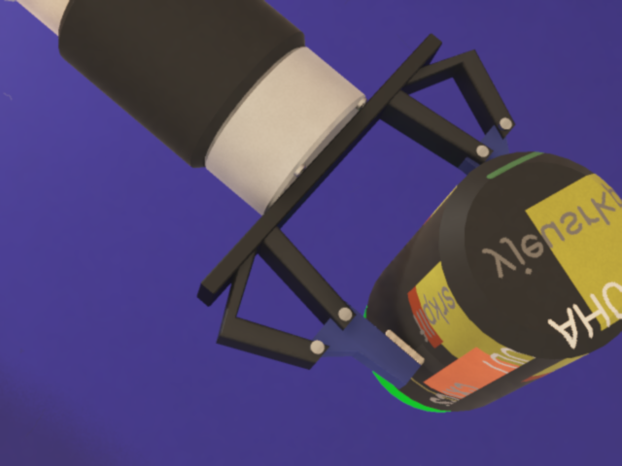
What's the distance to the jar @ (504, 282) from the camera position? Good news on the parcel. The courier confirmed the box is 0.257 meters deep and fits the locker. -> 0.322 meters, roughly.
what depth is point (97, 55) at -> 0.374 meters, roughly.
